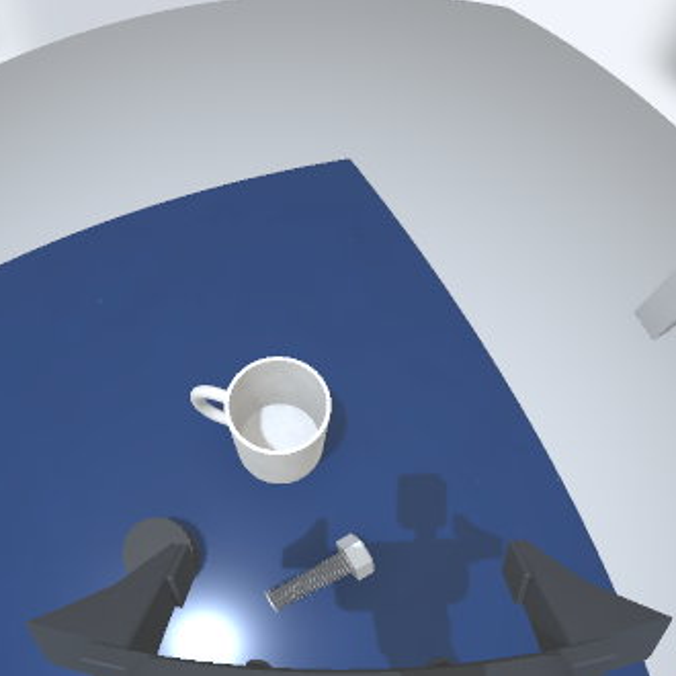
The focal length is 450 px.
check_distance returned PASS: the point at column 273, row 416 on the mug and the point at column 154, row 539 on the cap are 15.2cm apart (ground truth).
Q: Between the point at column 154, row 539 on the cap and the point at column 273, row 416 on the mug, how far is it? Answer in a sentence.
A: The 3D distance between the point at column 273, row 416 on the mug and the point at column 154, row 539 on the cap comes to 15.2cm.
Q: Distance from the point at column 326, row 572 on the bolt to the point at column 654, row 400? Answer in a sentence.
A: The Euclidean distance from the point at column 326, row 572 on the bolt to the point at column 654, row 400 measures 167.6cm.
